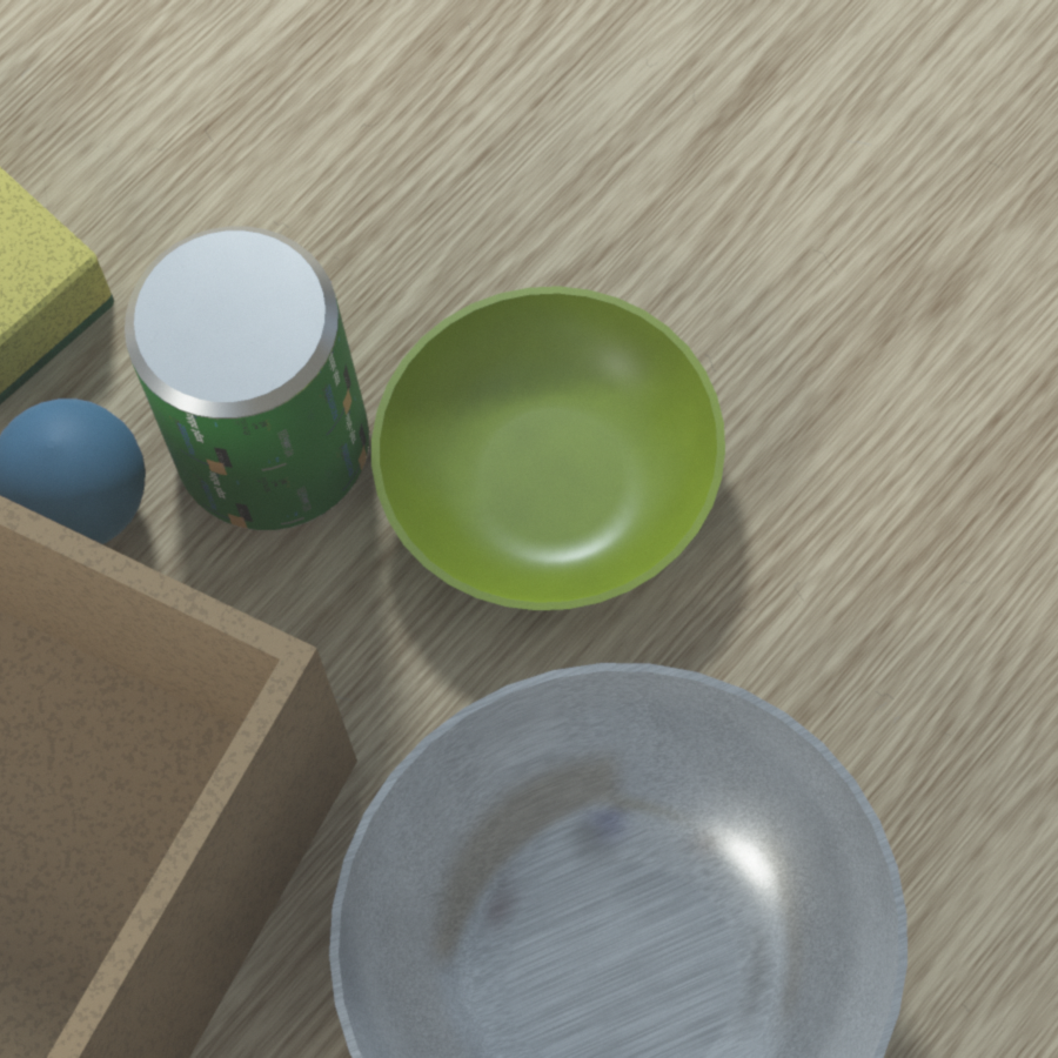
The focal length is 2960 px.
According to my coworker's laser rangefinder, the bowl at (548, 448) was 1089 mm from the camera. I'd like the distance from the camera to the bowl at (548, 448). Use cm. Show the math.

Depth = 108.9 cm (given)
No estimate is needed, so the answer is 108.9 cm.
